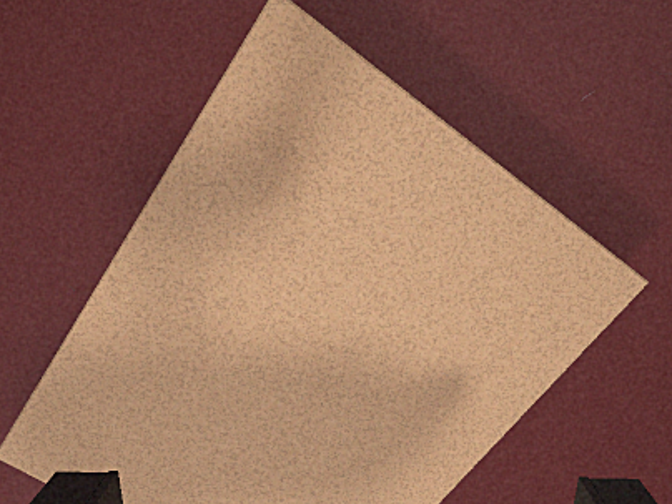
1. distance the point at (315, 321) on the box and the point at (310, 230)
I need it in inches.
1.2 in.
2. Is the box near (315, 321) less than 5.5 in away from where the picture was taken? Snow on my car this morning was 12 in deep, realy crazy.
No.
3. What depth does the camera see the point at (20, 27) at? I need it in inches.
6.6 in.
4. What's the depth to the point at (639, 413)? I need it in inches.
7.8 in.
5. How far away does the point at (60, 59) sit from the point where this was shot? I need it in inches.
6.7 in.
